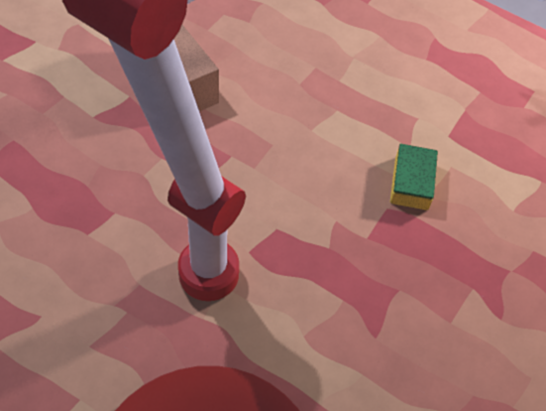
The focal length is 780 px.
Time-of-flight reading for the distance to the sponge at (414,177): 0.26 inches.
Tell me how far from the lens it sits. That 0.26 inches doesn't fit this picture. I'd estimate 43.1 inches.
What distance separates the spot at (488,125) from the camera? 47.3 inches
